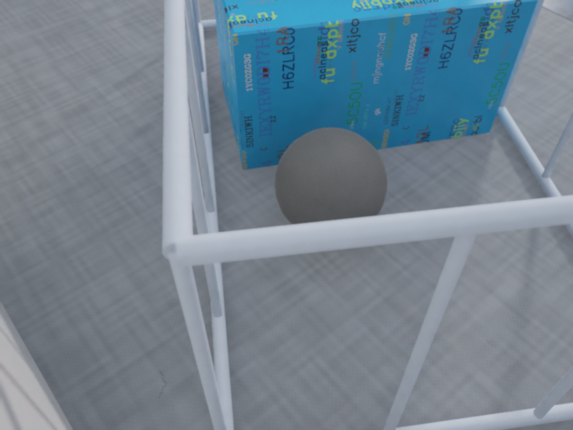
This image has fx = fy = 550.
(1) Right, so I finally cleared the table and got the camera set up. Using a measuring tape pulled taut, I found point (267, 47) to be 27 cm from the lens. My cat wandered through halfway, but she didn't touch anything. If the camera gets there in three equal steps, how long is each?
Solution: 9 cm.
